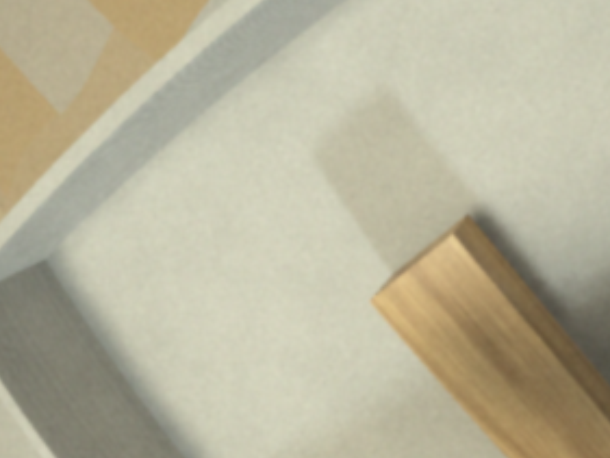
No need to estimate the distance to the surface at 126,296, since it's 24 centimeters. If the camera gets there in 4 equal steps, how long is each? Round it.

It works out to 6 centimeters.

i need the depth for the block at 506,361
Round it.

The z-distance from the camera to the block at 506,361 is 18 centimeters.

